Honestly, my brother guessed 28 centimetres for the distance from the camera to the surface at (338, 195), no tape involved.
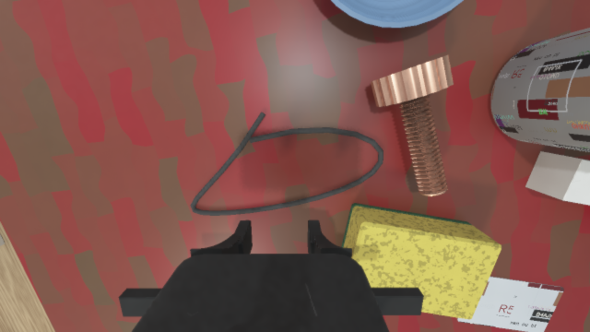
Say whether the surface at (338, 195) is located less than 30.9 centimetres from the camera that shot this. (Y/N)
Y.
